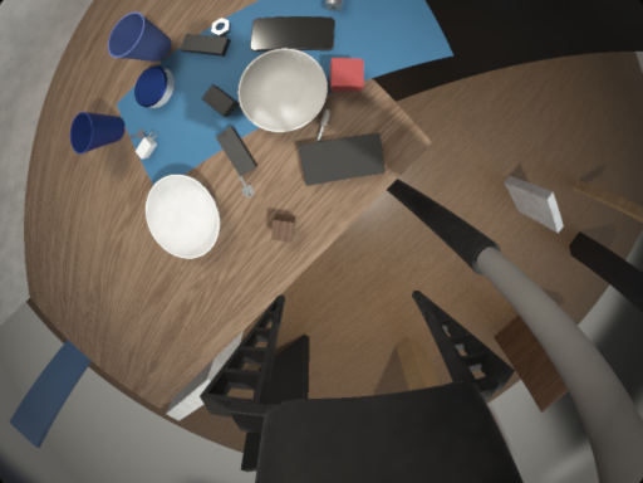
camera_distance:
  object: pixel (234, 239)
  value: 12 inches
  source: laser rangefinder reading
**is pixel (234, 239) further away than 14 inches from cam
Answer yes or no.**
no

